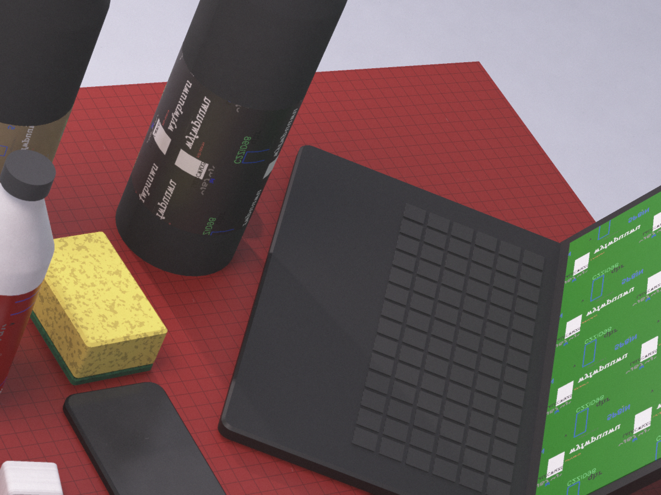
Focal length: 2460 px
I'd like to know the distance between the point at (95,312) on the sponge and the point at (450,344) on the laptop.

0.9 ft

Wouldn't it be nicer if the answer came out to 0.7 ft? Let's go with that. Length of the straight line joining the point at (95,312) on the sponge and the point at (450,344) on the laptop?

0.9 ft

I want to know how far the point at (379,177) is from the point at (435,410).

0.8 ft

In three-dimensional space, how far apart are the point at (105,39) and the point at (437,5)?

1.7 ft

